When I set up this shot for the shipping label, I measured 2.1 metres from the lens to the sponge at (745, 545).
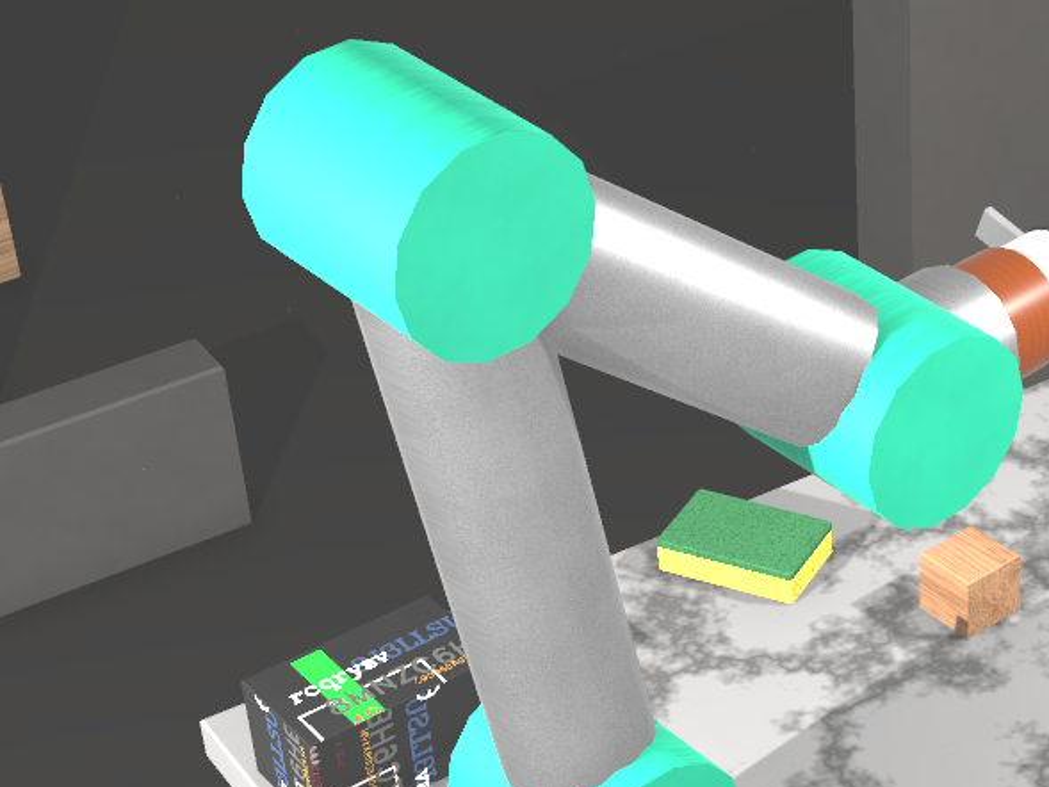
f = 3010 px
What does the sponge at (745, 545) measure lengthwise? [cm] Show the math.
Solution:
Distance: about 210.0 cm, as given
Edges: (668, 526), (822, 565)
Size in pixels = sqrt((822 - 668)^2 + (565 - 526)^2) = 159 px
Real size = distance * size in pixels / focal length = 210.0 * 159 / 3010 = 11.1 cm
